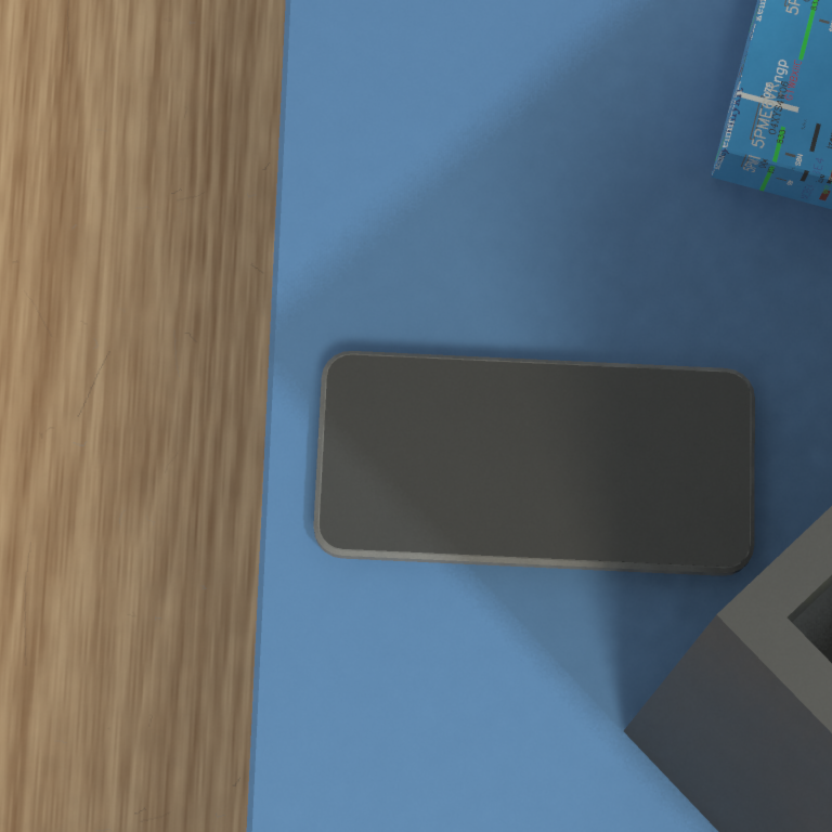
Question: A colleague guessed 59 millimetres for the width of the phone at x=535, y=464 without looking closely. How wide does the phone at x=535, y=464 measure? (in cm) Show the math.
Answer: Depth ≈ 86.2 cm
Edge pixels: (532, 567), (541, 360)
Size in pixels = √((541 - 532)² + (567 - 360)²) = 207 px
Focal length ≈ 2450 px
Actual size = depth × size in pixels / focal length = 86.2 × 207 / 2450 = 7.3 cm
